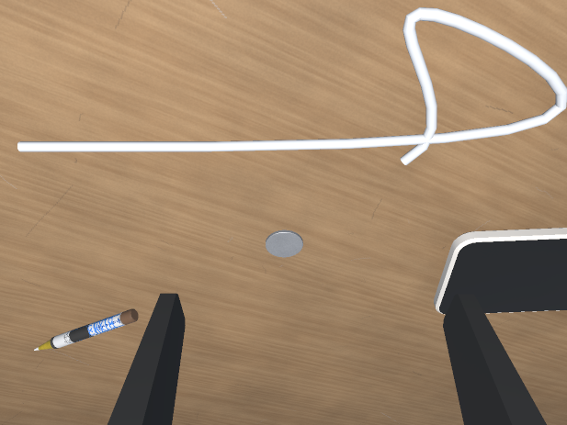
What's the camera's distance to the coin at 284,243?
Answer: Somewhere near 0.265 m.
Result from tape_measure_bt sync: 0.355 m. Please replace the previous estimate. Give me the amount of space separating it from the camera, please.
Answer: From what you told me, 0.355 m.
